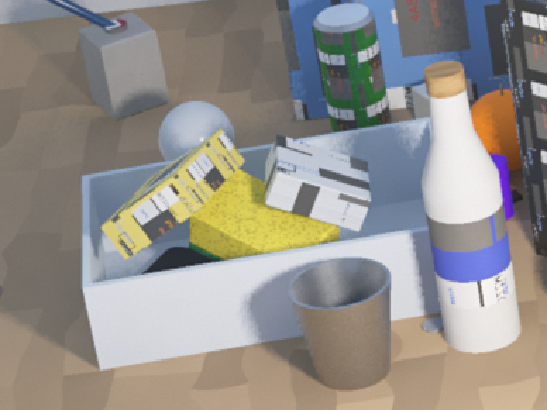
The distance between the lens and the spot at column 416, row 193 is 2.75 metres.
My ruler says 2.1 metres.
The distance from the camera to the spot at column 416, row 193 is 2.1 metres.
